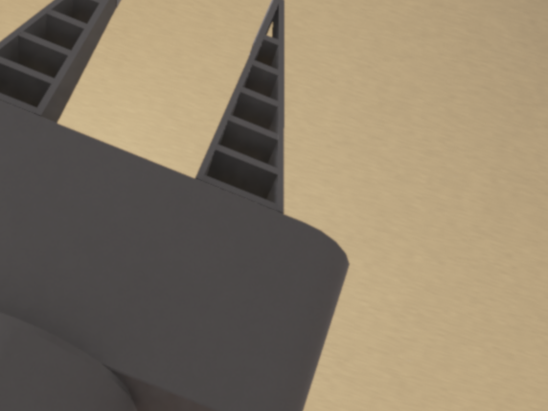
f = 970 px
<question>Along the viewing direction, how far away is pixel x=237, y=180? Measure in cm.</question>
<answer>Roughly 31.7 cm.</answer>
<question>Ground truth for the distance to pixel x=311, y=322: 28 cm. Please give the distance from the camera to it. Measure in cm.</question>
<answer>28 cm.</answer>
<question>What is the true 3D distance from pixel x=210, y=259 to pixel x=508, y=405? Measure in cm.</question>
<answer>Roughly 120.6 cm.</answer>
